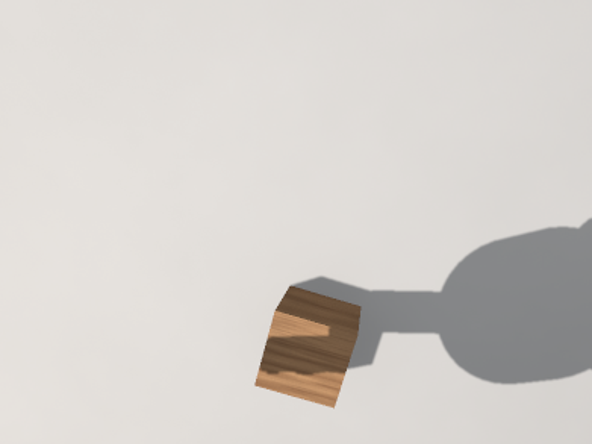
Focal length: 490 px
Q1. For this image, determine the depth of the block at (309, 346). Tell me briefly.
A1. Roughly 21.9 cm.

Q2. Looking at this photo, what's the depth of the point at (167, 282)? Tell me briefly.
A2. Somewhere near 26.7 cm.

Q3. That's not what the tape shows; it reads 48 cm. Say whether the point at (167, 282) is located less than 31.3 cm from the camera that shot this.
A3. No.

